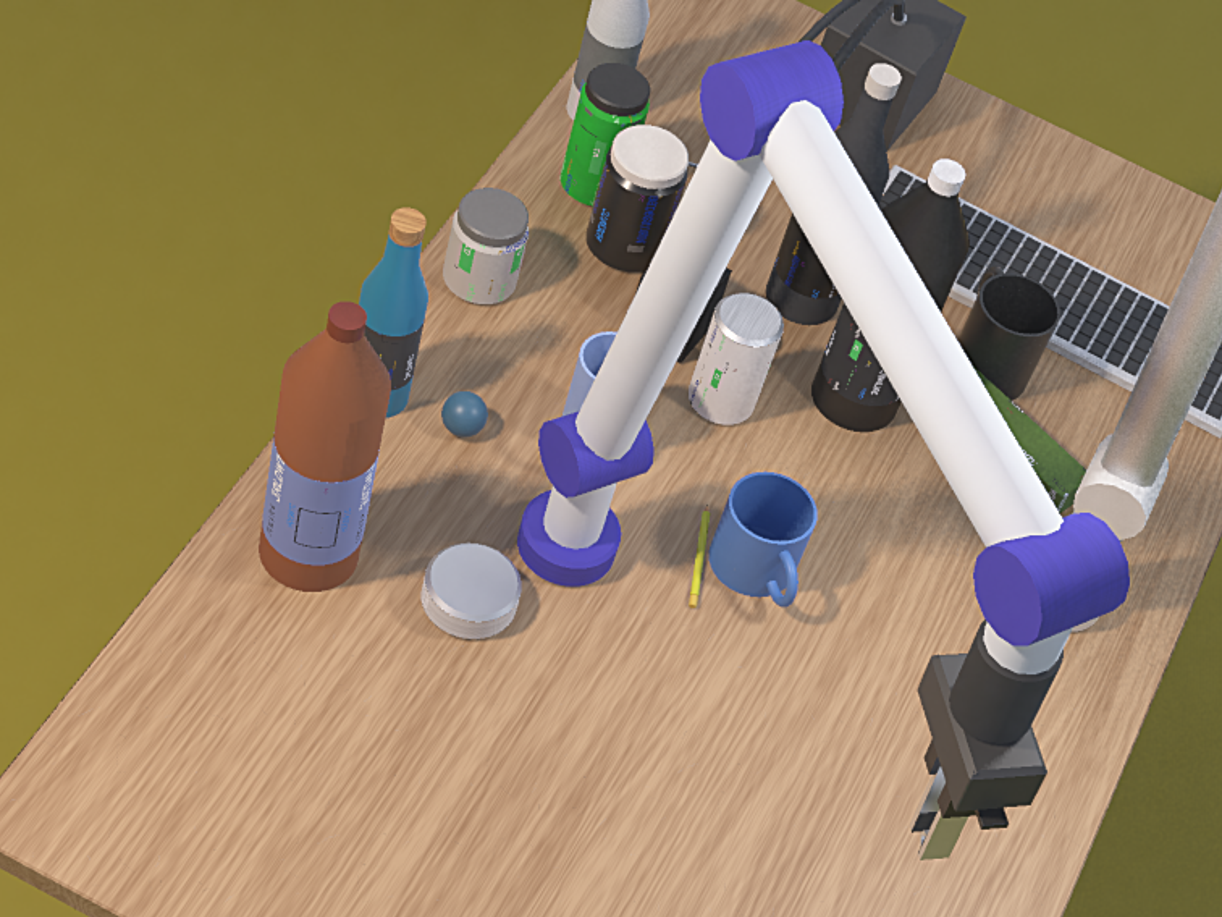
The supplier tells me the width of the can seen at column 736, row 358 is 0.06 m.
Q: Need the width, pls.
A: 0.06 m.
